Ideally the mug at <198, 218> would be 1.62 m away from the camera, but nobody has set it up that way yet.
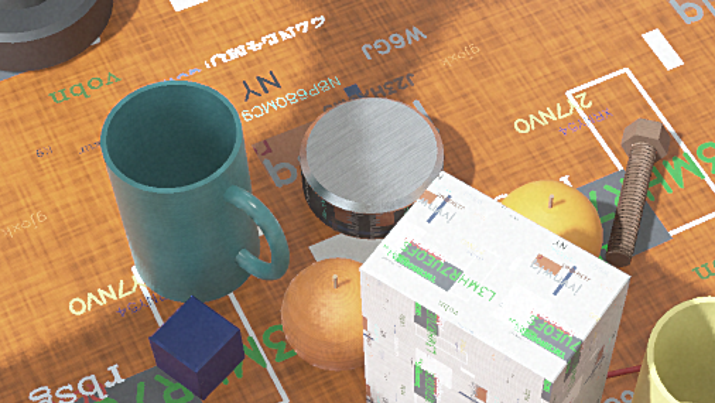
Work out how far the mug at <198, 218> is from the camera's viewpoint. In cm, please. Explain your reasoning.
True span ≈ 7.2 cm
Edge pixels: (120, 212), (248, 170)
Span in pixels = sqrt((248 - 120)^2 + (212 - 170)^2) = 135 px
Focal length ≈ 1490 px
Distance from the camera = focal length * true span / span in pixels = 1490 * 7.2 / 135 = 79.5 cm
